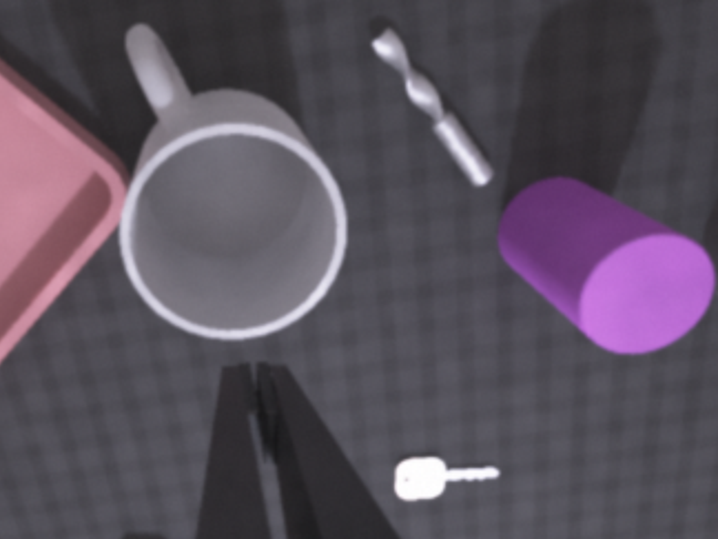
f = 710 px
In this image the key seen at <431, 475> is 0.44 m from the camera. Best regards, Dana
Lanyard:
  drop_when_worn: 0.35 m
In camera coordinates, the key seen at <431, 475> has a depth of 0.44 m.
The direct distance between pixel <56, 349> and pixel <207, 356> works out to 0.084 m.
